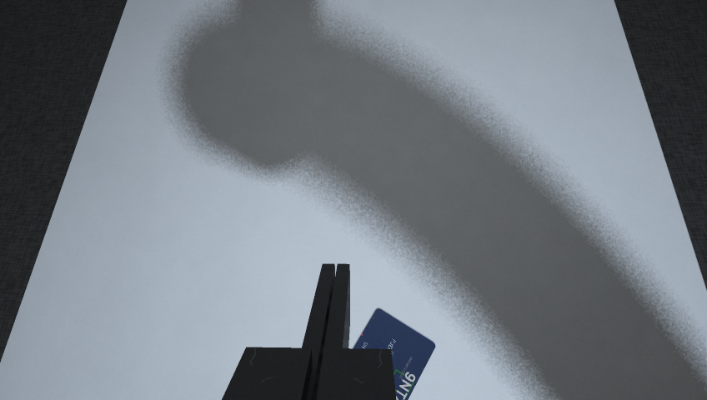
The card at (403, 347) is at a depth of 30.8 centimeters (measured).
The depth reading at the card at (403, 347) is 30.8 centimeters.
